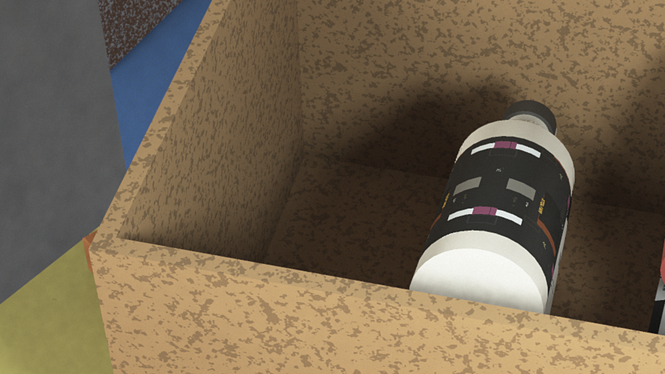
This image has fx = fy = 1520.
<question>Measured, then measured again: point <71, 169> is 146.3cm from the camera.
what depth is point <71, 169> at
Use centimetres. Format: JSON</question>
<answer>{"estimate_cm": 146.3}</answer>
